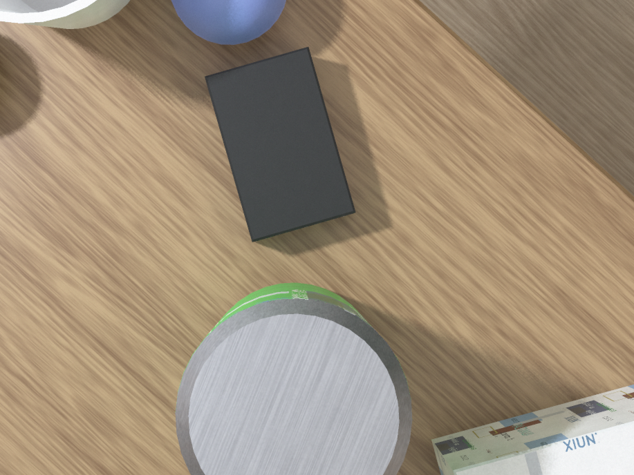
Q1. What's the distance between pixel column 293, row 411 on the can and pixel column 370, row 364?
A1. 25 millimetres

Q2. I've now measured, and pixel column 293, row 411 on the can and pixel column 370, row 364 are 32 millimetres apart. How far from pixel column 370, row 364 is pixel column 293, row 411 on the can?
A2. 32 millimetres

